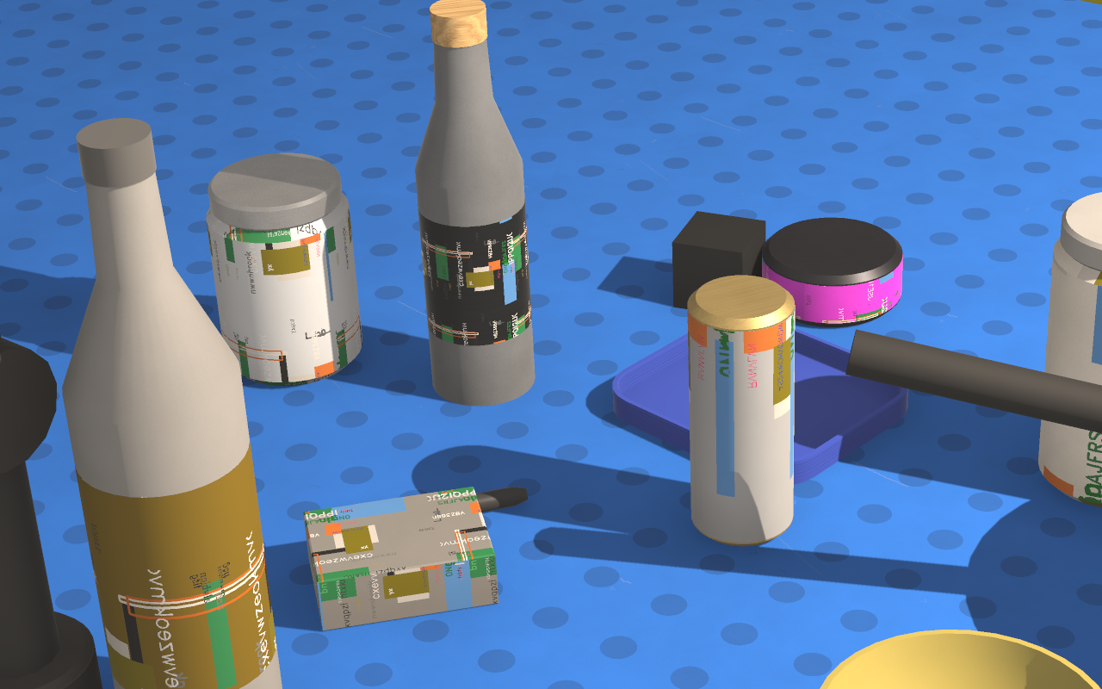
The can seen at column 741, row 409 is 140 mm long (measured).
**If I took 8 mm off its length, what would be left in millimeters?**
132 mm.

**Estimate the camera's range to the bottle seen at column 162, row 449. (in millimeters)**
Approx. 950 mm.

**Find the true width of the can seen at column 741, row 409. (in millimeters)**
Approx. 52 mm.

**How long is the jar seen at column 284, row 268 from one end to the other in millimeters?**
Approx. 135 mm.

